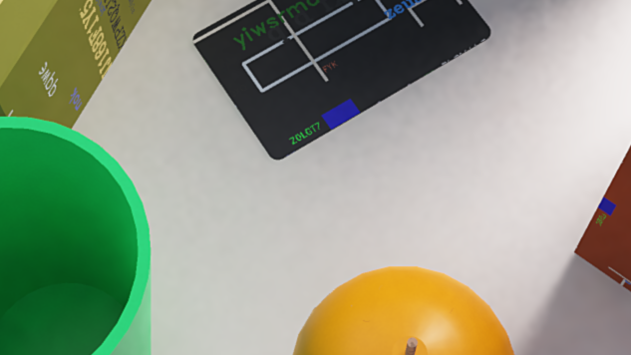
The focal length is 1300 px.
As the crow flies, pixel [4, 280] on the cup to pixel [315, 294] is 92 mm.
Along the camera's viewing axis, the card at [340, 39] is 429 mm out.
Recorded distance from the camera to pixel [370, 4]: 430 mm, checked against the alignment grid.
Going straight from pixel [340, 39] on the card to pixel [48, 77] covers 99 mm.
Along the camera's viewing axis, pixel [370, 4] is 430 mm out.
